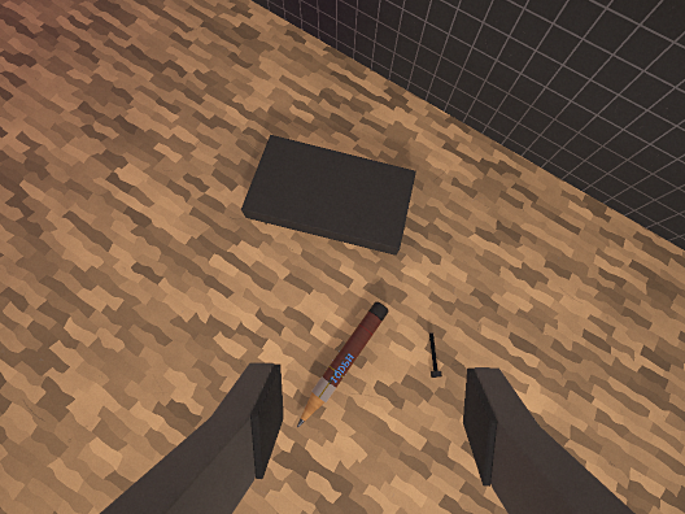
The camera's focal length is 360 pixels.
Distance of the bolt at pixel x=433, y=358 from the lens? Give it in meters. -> 0.306m
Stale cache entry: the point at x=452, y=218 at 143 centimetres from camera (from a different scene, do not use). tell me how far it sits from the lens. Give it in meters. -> 0.351m
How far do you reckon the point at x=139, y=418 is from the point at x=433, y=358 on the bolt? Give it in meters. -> 0.24m
